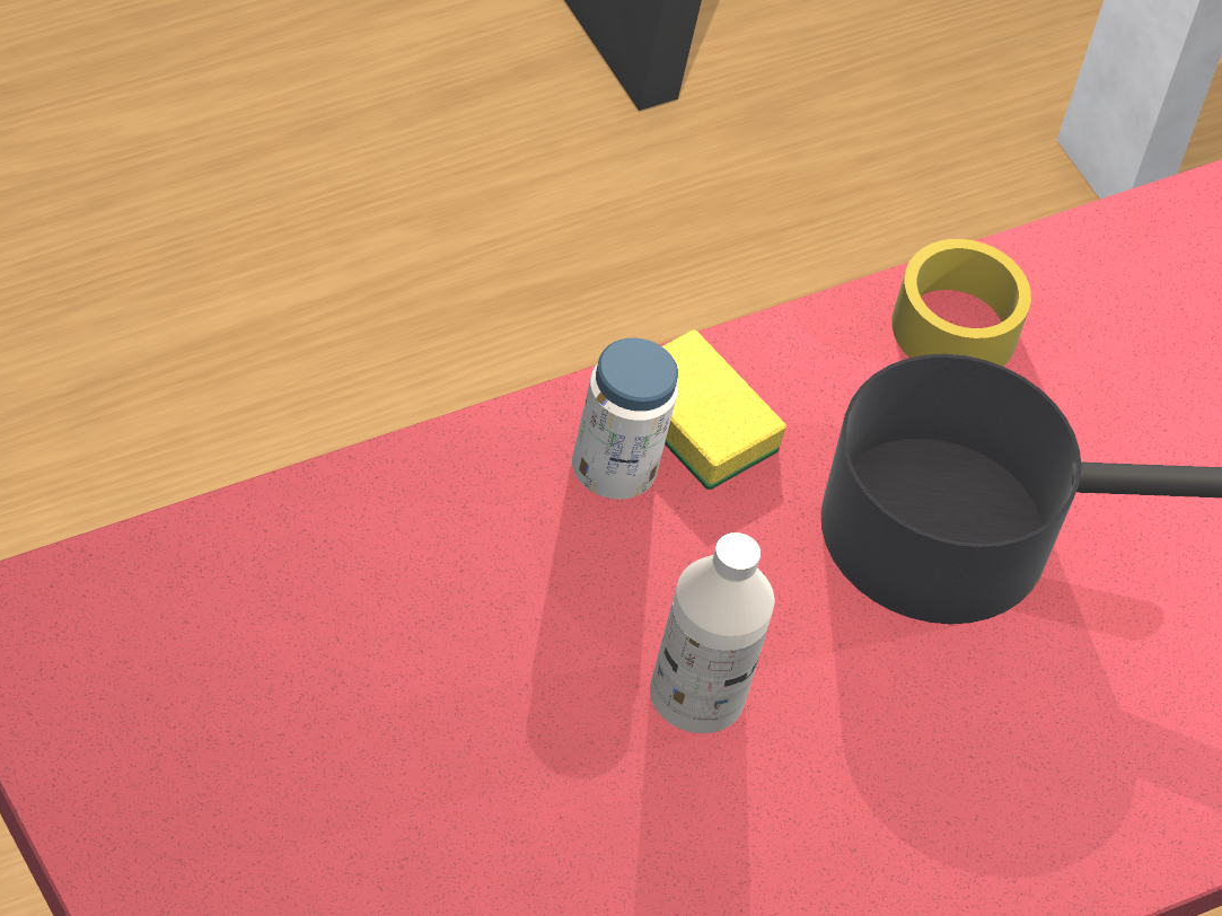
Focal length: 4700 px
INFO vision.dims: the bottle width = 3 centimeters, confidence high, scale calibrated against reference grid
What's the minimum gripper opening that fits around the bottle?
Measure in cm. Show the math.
Real span = 3.0 cm, as given
Answer: 3.0 cm
